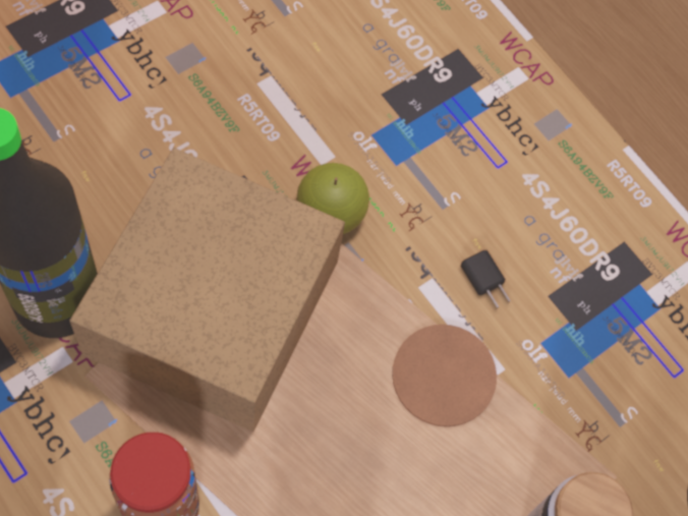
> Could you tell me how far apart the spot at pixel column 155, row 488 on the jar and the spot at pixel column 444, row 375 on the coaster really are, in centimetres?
Estimated: 29.6 cm.
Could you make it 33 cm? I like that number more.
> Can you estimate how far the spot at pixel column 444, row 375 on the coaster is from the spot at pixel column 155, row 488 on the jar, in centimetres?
Somewhere around 29.6 cm.
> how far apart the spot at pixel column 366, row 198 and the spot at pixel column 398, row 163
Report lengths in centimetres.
About 8.4 cm, straight-line.
